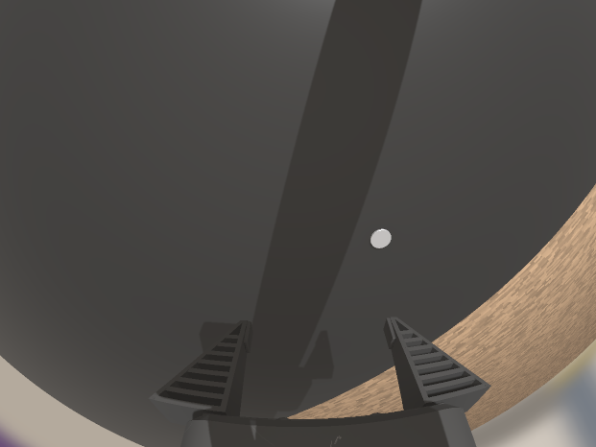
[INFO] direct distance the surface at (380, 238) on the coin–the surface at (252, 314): 5.9 inches.
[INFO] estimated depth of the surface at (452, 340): 53.8 inches.
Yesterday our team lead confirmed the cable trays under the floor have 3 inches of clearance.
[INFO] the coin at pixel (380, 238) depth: 9 inches.
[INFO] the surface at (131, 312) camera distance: 10.9 inches.
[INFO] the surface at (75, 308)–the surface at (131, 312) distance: 4.4 inches.
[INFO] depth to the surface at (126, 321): 11.3 inches.
